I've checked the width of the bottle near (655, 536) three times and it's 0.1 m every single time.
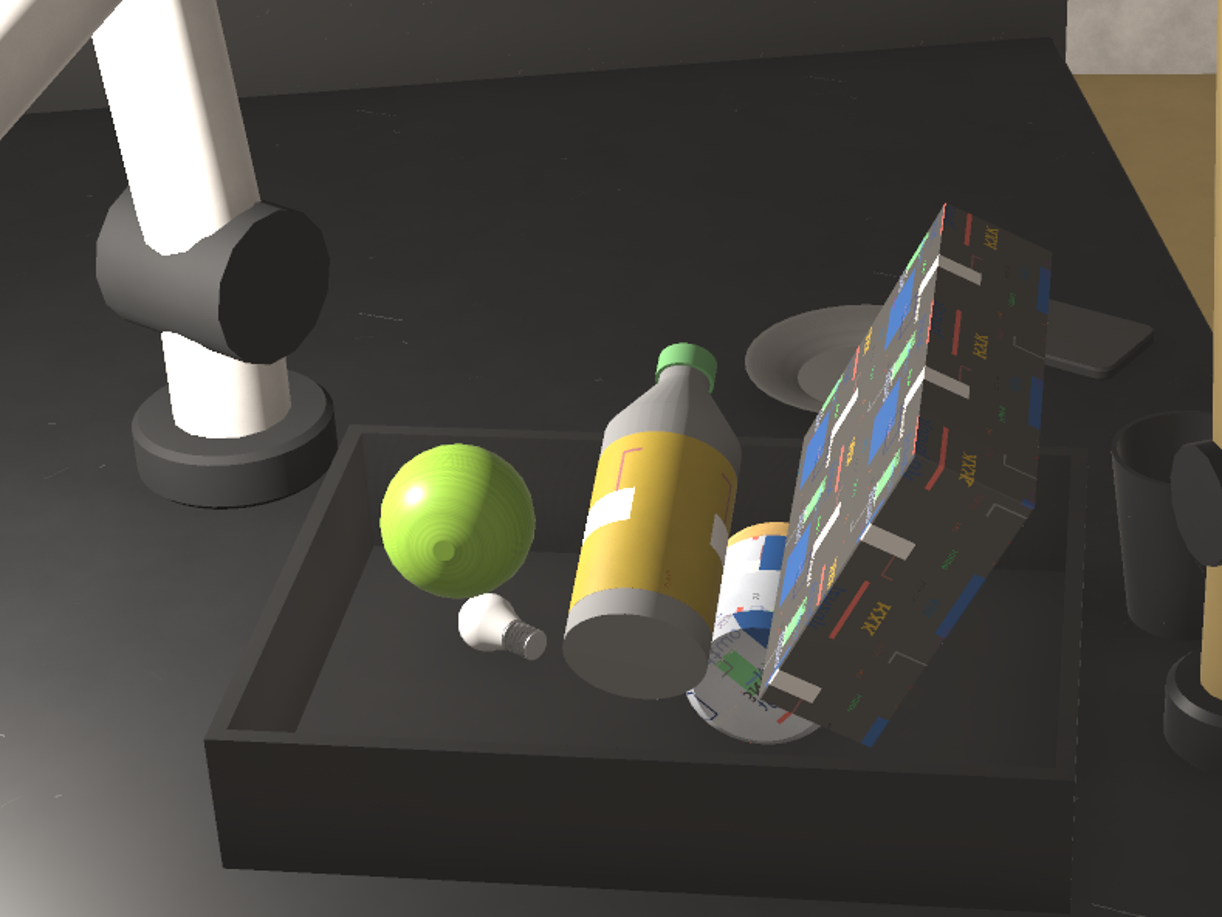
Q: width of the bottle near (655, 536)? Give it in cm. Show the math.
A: Real size ≈ 10.0 cm (given)
There's nothing to calculate: the width is 10.0 cm.
